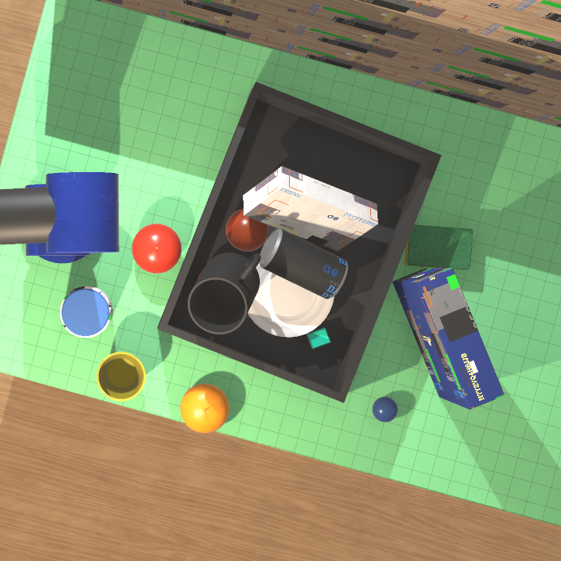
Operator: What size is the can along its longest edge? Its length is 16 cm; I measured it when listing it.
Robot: 16 cm
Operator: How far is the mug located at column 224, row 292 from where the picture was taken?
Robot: Around 337 cm
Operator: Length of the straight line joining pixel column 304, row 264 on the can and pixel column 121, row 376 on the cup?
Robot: Around 42 cm
